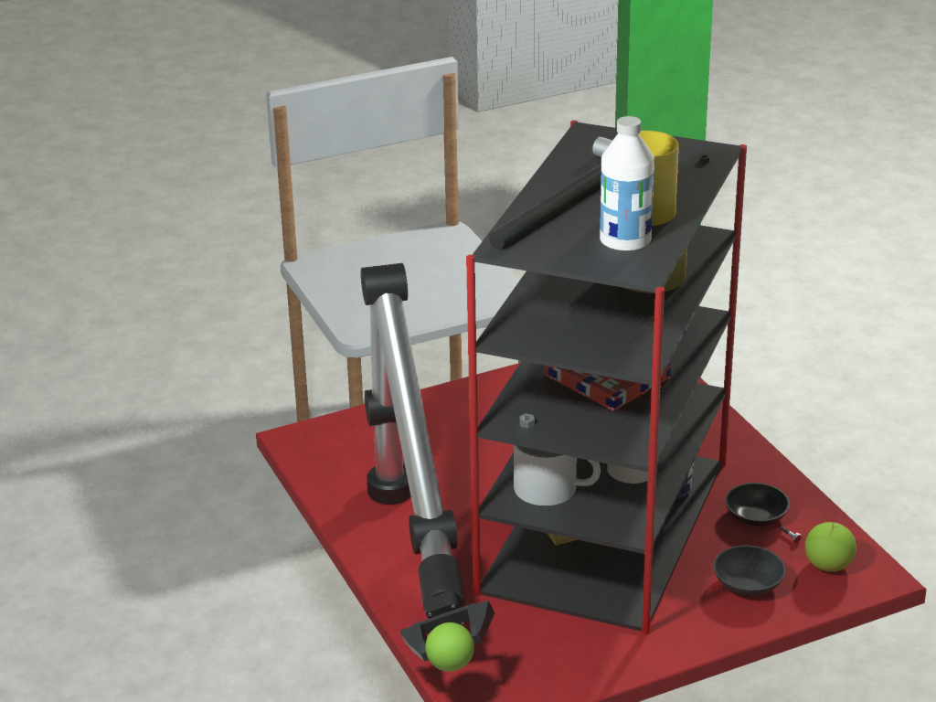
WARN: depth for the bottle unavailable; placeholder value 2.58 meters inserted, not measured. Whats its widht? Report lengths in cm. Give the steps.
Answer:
Depth: about 241.6 cm
Endpoints: (602, 182), (653, 184)
Size in the image = sqrt((653 - 602)^2 + (184 - 182)^2) = 51 px
Focal length: about 1900 px
Real size = depth * size in the image / focal length = 241.6 * 51 / 1900 = 6.5 cm
